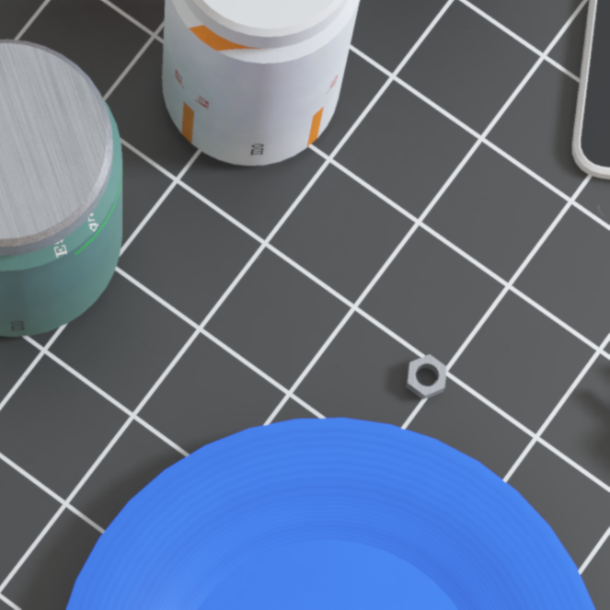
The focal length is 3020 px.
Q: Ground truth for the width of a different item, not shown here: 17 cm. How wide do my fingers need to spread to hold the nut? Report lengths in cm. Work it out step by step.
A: Depth ≈ 104.5 cm
Edge pixels: (408, 374), (445, 378)
Apparent size = √((445 − 408)² + (378 − 374)²) = 37 px
Physical size = depth × apparent size / focal length = 104.5 × 37 / 3020 = 1.3 cm
